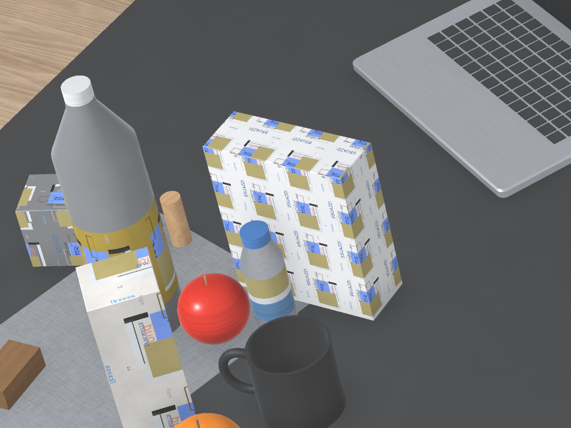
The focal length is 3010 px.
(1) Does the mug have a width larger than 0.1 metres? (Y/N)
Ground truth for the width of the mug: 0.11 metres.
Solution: Y
